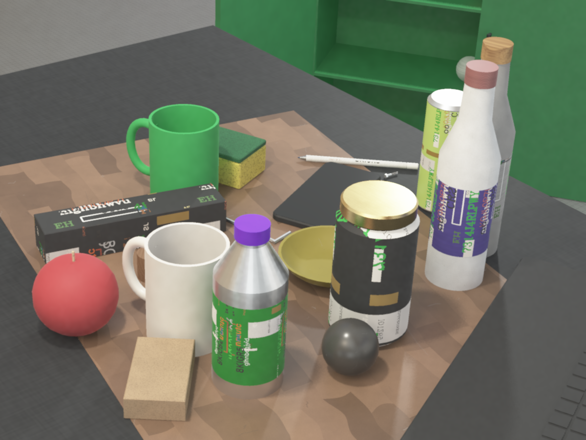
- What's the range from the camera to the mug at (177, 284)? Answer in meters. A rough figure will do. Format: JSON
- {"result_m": 0.99}
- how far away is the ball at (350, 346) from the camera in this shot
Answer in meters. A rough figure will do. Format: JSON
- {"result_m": 0.98}
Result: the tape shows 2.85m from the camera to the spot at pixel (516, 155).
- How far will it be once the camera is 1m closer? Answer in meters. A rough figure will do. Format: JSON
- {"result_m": 1.85}
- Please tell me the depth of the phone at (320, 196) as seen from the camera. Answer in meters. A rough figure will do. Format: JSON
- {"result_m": 1.28}
